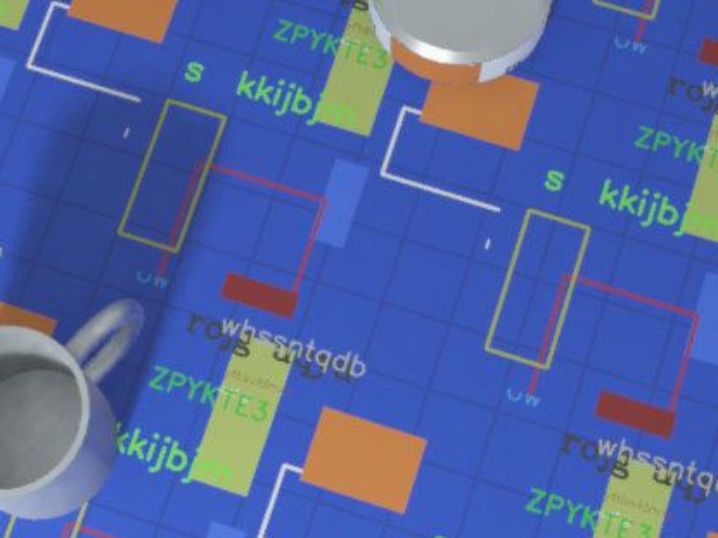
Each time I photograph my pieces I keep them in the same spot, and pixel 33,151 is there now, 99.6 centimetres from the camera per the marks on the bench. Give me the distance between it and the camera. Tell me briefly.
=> 99.6 centimetres, as you mentioned.
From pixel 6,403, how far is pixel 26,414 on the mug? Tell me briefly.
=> It comes to 1.4 centimetres.
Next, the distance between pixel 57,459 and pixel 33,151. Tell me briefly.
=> It comes to 18.7 centimetres.
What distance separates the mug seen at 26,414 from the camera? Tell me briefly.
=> That's 95.1 centimetres.
